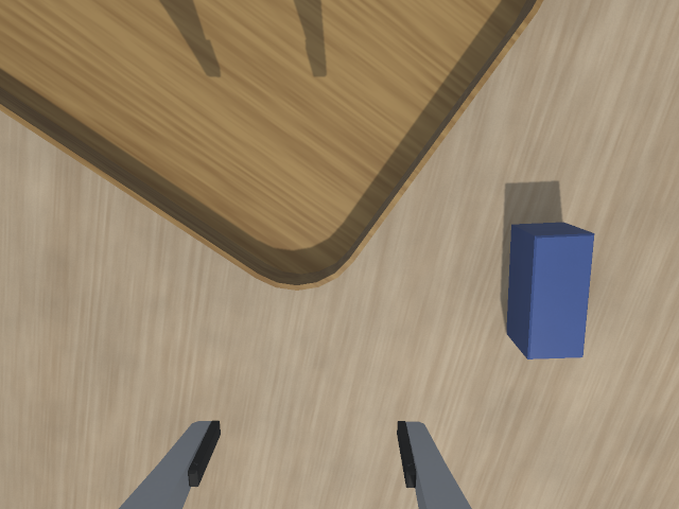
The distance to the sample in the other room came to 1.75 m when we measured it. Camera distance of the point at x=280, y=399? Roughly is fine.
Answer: Maybe 0.29 m.
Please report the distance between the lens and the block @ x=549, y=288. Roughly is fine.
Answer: Roughly 0.23 m.
